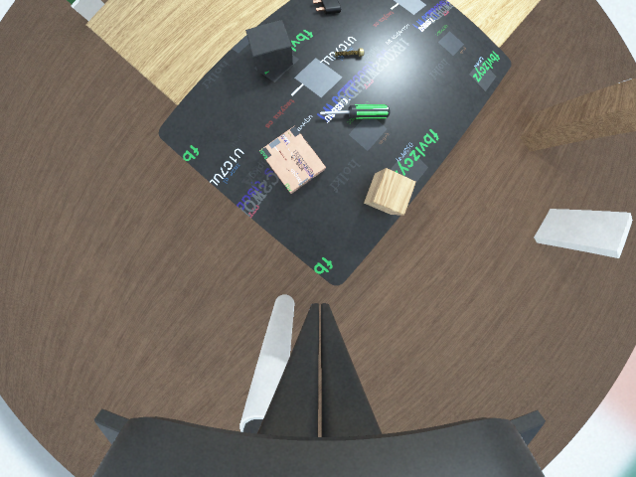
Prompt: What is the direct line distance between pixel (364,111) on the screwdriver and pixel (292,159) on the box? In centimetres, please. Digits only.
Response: 13.6

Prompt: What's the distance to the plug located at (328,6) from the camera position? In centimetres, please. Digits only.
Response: 36.1

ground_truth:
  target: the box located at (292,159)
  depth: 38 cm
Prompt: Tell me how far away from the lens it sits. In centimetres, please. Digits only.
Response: 38

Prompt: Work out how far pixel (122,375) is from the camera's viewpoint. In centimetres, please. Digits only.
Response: 122.8

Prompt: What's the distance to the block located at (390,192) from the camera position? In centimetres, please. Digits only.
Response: 35.8

